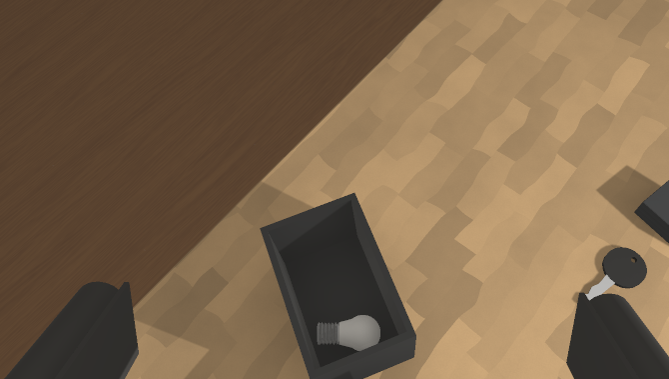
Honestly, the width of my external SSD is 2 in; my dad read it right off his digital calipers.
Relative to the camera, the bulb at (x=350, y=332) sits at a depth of 14.3 in.
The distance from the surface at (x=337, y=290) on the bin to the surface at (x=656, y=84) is 11.8 in.
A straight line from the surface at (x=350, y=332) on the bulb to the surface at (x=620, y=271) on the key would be 7.3 in long.
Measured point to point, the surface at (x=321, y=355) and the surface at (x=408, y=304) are 2.6 in apart.
